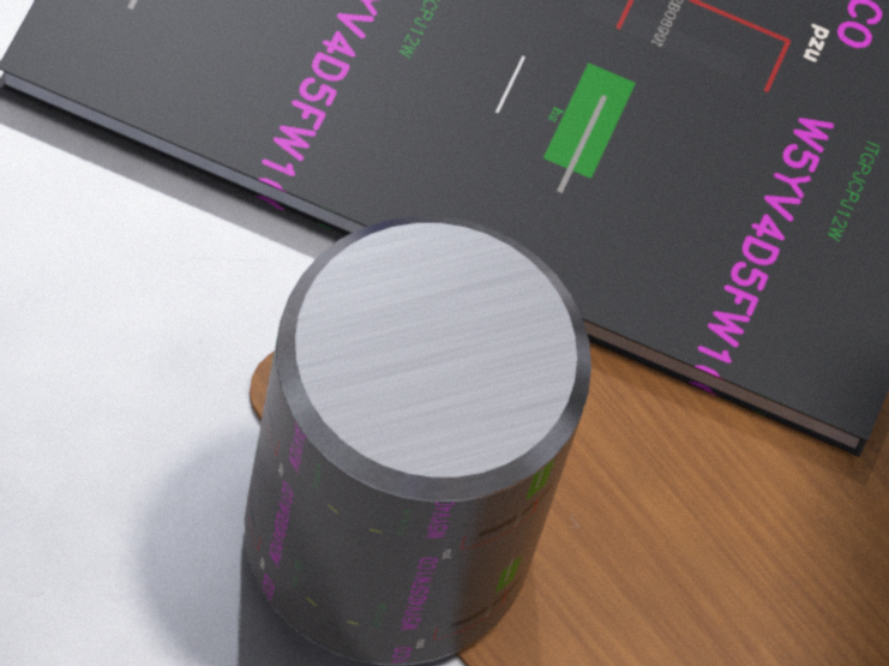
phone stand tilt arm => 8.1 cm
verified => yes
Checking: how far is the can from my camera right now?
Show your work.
Actual span ≈ 7.3 cm
Opposite edges: (267, 392), (556, 489)
Apparent span = sqrt((556 - 267)^2 + (489 - 392)^2) = 305 px
Focal length ≈ 4170 px
Depth = focal length * actual span / apparent span = 4170 * 7.3 / 305 = 99.8 cm
